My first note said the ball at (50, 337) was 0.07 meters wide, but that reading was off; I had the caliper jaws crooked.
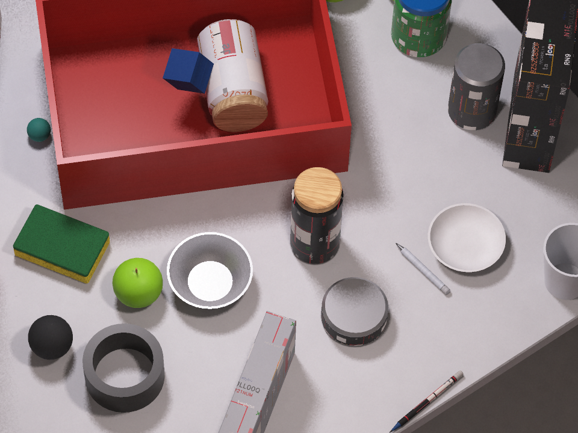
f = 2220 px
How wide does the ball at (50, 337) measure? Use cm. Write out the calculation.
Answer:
Distance ~ 279.4 cm
Edges: (27, 337), (72, 337)
Size in the image = 72 - 27 = 45 px
Physical size = distance * size in the image / focal length = 279.4 * 45 / 2220 = 5.7 cm
